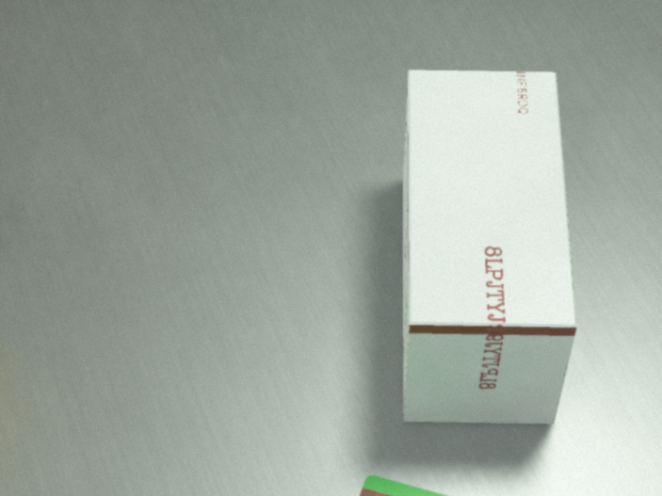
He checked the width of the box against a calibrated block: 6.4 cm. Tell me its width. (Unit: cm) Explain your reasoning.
Real size ≈ 6.4 cm (as stated)
So the width is 6.4 cm.
